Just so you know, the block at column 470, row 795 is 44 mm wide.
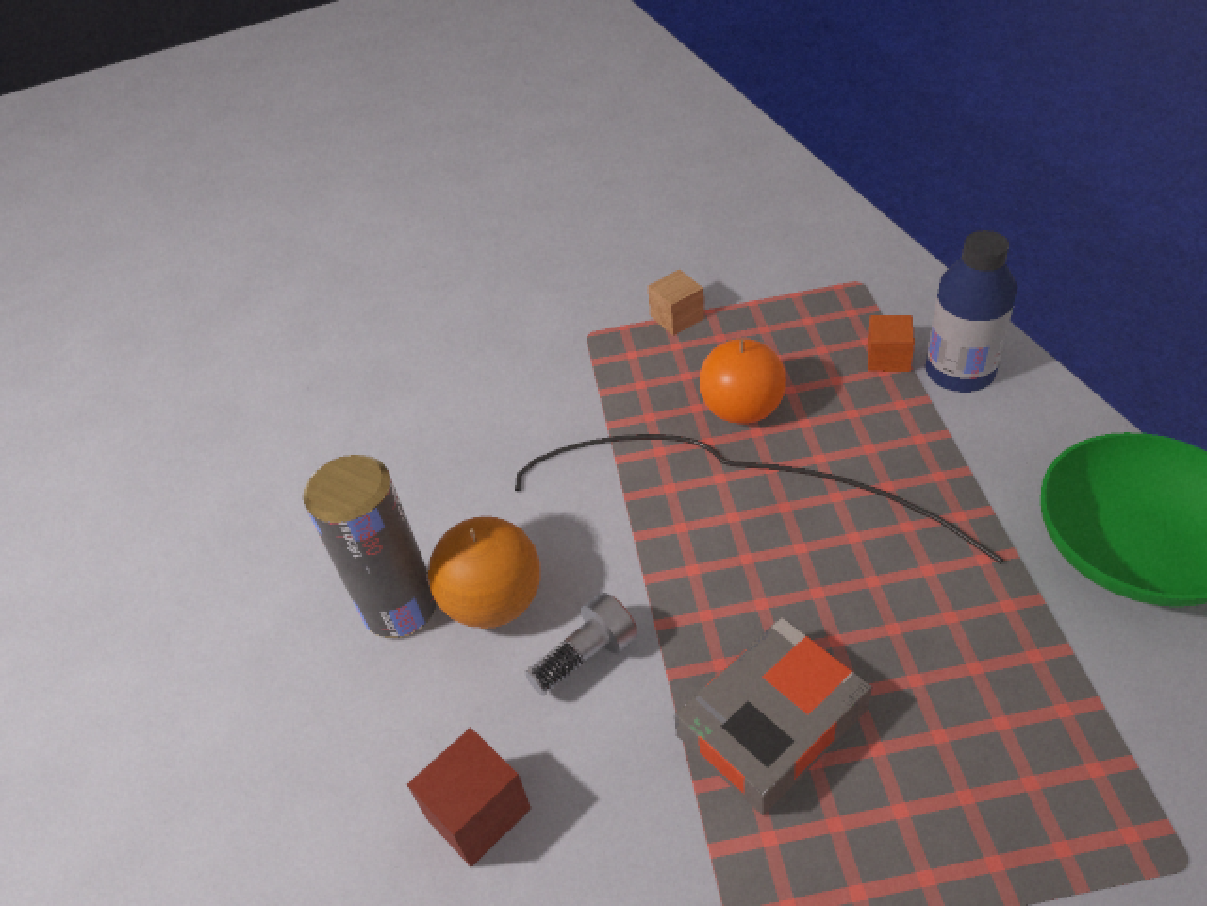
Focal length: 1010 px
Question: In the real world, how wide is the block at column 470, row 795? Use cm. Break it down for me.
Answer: True span = 4.4 cm (from the question)
So the width is 4.4 cm.
